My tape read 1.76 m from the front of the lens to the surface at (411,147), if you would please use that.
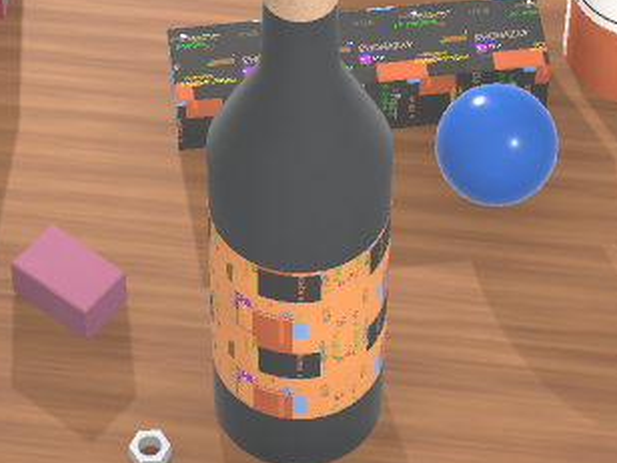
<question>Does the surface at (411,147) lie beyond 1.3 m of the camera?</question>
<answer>Yes.</answer>
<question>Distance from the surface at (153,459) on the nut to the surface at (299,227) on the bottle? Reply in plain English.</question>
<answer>Straight line: 0.2 m.</answer>
